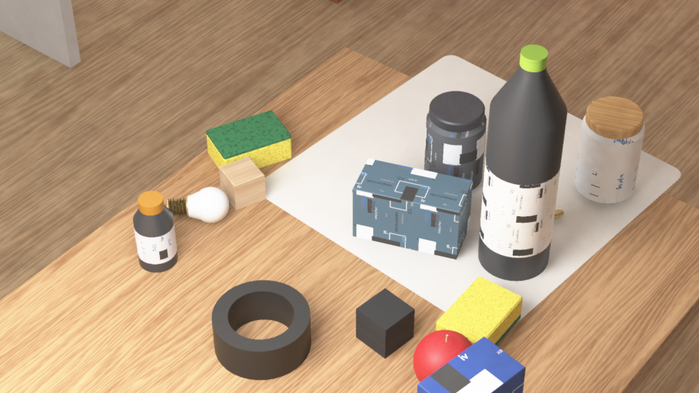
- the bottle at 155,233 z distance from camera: 1.7 meters
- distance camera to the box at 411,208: 1.7 meters
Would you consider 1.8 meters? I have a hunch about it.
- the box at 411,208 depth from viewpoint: 1.7 meters
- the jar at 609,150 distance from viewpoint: 1.7 meters
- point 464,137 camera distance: 1.7 meters
